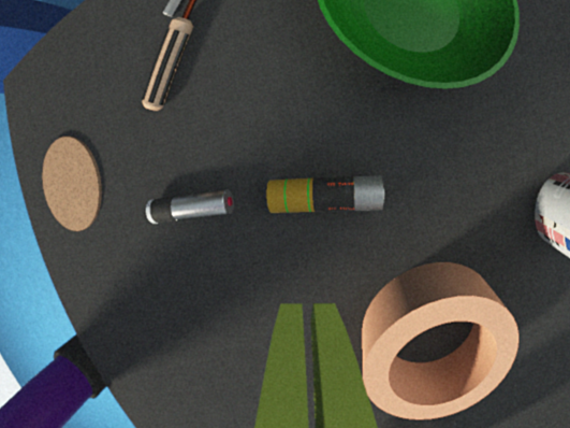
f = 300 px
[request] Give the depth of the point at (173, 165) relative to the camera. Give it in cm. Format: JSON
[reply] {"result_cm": 21.2}
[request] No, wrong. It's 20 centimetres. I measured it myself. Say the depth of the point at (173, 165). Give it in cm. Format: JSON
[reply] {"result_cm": 20}
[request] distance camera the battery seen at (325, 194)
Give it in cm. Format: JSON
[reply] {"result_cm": 16.5}
